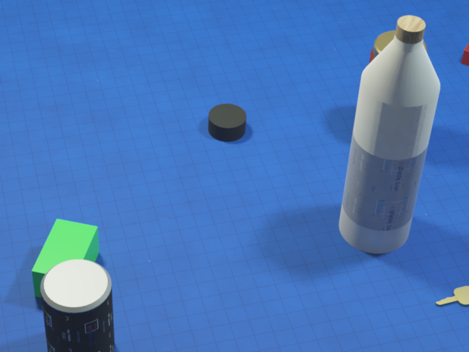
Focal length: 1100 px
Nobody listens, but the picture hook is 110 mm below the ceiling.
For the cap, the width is 51 mm.
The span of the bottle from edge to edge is 85 mm.
